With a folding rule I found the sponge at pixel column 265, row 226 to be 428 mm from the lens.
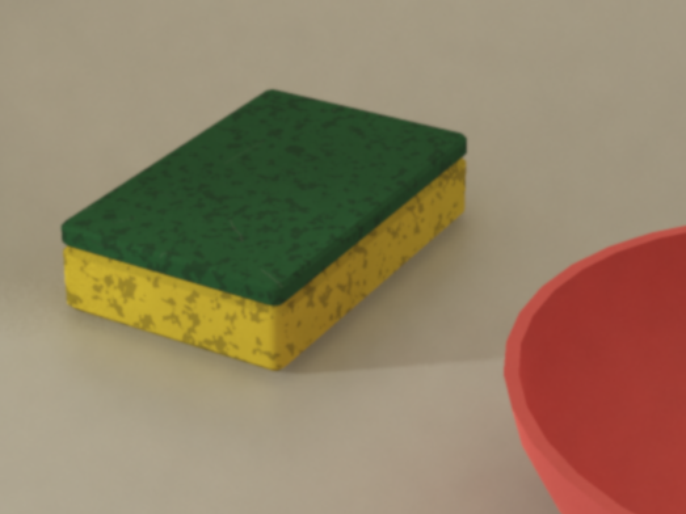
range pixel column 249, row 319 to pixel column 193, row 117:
136 mm.
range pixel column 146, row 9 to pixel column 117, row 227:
195 mm.
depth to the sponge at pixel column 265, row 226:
428 mm.
